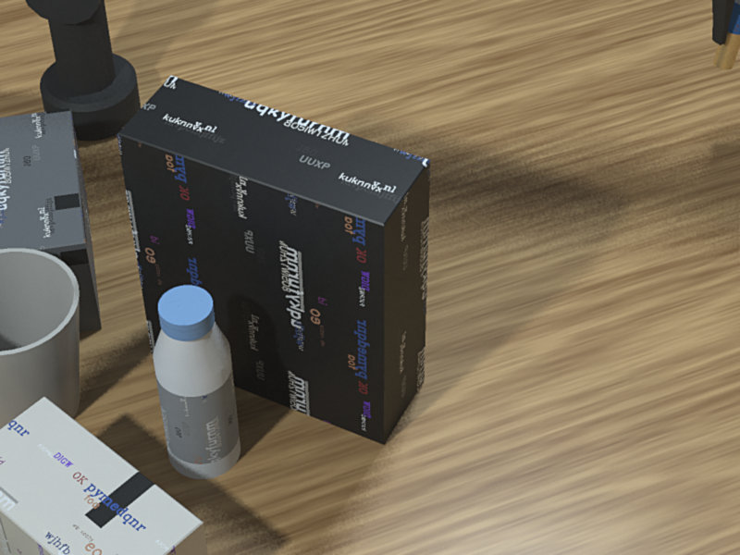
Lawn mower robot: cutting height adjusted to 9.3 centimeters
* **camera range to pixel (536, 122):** 118 centimeters
